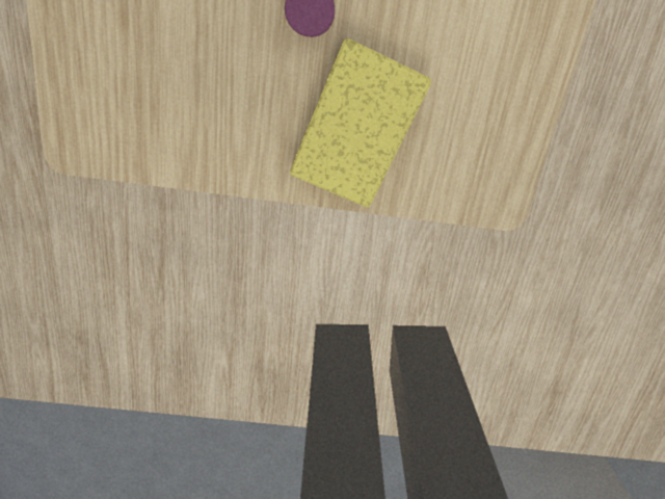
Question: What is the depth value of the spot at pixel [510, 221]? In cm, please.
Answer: Approximately 43.1 cm.

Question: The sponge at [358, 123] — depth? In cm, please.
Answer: Roughly 37.1 cm from the viewpoint.

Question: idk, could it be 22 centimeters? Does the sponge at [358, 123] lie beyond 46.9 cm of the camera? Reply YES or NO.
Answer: NO

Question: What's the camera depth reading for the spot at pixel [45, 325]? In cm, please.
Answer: Depth: 47.9 cm.

